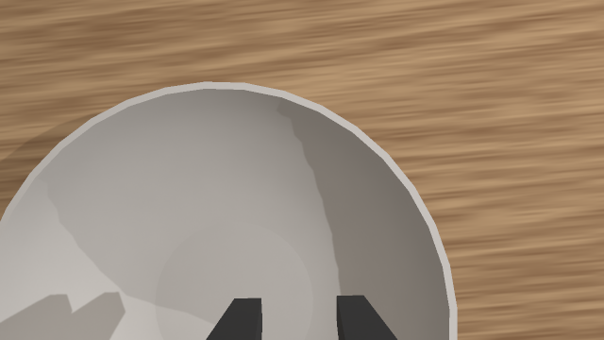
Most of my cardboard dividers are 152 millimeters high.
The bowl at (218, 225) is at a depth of 265 millimeters.
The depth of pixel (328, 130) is 225 millimeters.
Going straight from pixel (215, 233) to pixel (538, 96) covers 179 millimeters.
